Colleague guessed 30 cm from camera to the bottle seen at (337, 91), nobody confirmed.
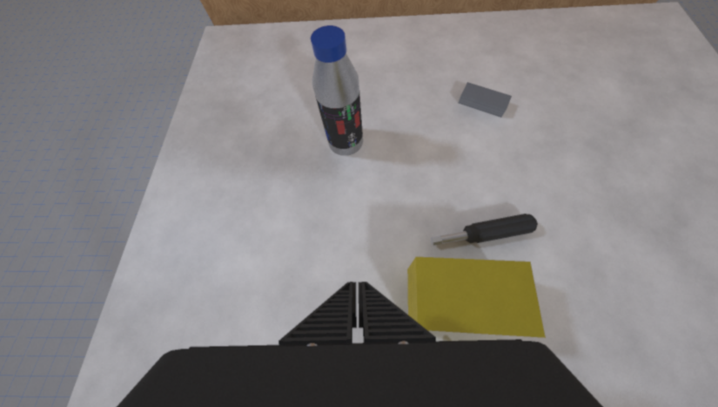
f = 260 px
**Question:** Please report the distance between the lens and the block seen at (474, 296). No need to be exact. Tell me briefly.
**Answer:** About 21 cm.

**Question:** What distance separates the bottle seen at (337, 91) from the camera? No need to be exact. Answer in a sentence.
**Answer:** I'd estimate 25 cm.

